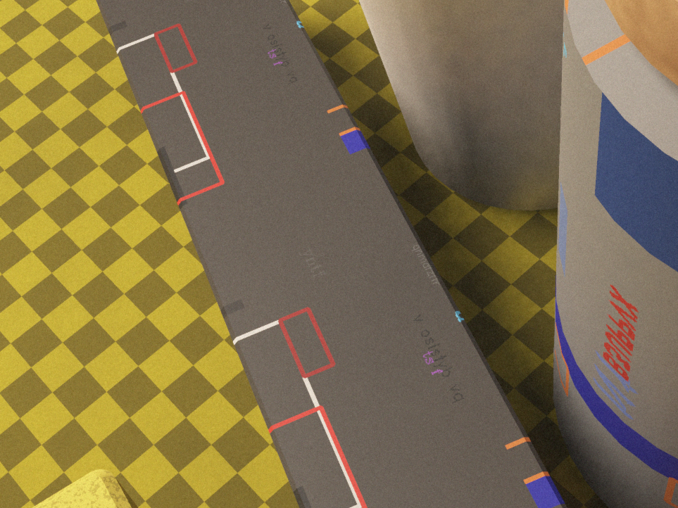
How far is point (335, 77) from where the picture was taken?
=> Close to 11.5 inches.
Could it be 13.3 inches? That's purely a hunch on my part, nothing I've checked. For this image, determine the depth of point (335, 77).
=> I'd estimate 11.5 inches.
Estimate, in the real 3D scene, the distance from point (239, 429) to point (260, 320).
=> ~2 inches
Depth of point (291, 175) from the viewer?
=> The depth is 8.5 inches.
